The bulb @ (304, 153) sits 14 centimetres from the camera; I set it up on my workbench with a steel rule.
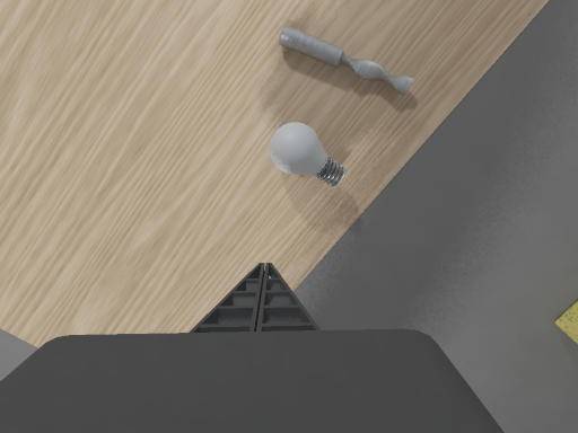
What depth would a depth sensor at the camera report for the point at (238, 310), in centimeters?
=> 9 centimetres
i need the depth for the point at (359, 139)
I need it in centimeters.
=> 17 centimetres
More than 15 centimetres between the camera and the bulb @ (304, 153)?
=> no
